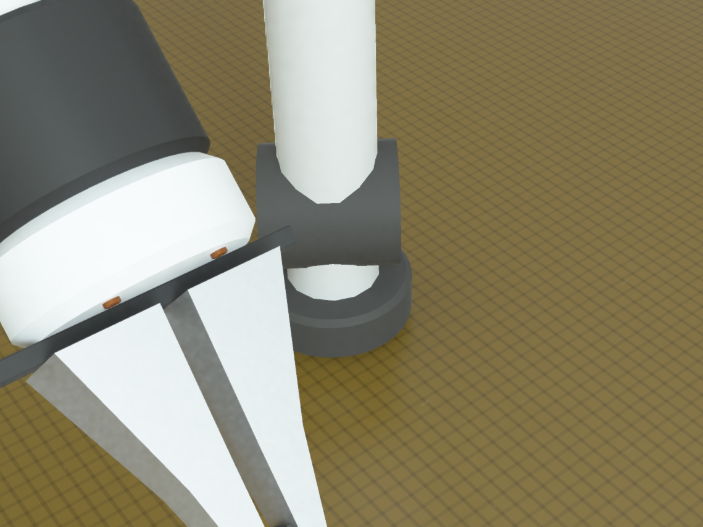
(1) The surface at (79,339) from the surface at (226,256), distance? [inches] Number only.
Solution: 2
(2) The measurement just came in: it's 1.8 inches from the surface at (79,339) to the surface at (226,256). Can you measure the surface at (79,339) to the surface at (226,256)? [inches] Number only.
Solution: 1.8
